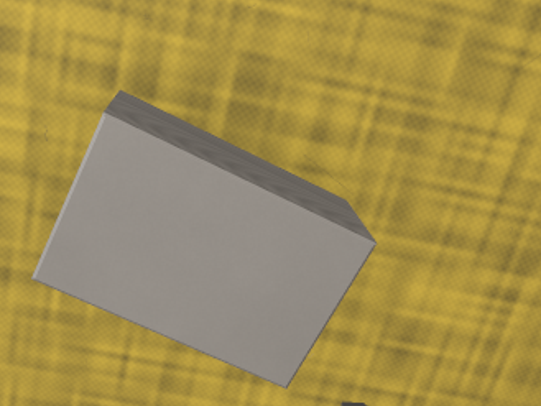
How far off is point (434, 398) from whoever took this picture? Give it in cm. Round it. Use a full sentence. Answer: The camera sees point (434, 398) at a depth of 24 cm.
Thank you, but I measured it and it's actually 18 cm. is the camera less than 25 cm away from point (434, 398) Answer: Yes
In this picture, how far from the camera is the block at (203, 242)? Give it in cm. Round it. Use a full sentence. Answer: The block at (203, 242) is at a depth of 13 cm.
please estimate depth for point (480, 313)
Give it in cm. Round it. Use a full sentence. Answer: Point (480, 313) sits 17 cm from the camera.
